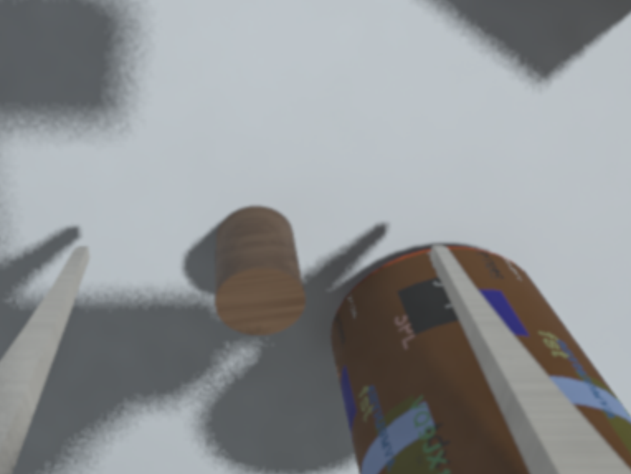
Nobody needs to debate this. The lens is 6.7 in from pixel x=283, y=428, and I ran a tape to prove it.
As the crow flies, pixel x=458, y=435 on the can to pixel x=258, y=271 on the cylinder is 1.7 in.
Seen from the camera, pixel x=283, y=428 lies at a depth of 6.7 in.
